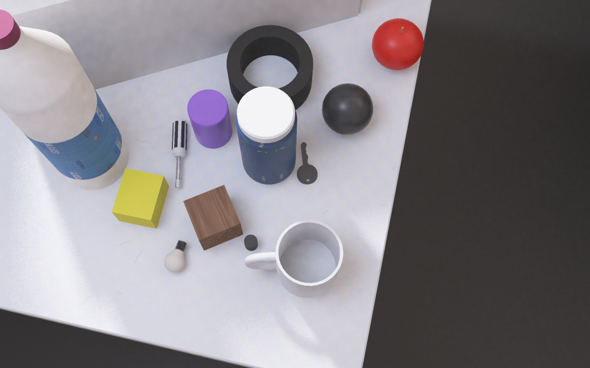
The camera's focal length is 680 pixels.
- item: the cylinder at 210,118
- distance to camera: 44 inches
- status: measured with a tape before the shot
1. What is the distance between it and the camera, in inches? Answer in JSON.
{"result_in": 44}
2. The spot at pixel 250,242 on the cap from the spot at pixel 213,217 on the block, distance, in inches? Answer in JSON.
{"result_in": 3.2}
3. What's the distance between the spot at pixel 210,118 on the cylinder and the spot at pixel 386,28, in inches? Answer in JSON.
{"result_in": 14}
